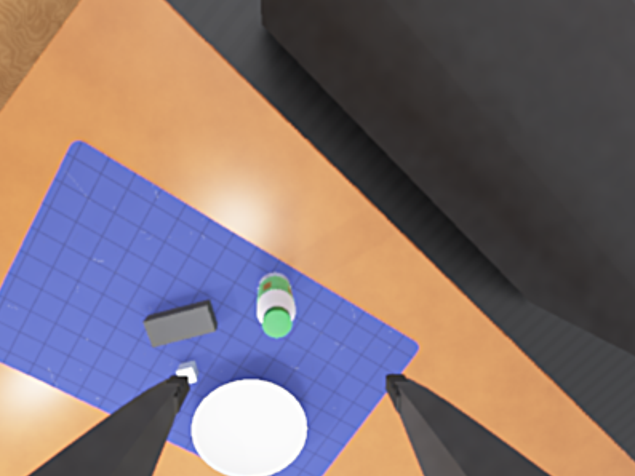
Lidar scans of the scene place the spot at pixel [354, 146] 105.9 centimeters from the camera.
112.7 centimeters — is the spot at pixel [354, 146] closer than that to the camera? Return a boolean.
true
